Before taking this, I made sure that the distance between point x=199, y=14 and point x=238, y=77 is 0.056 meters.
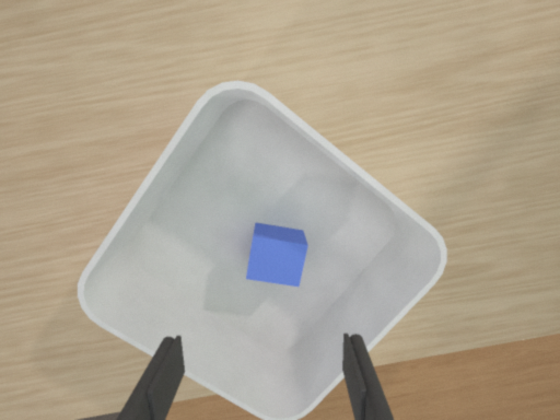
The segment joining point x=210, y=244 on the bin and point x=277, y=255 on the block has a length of 0.075 meters.
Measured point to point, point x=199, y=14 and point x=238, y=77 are 0.056 meters apart.
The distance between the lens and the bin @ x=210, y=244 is 0.301 meters.
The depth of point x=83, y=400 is 0.349 meters.
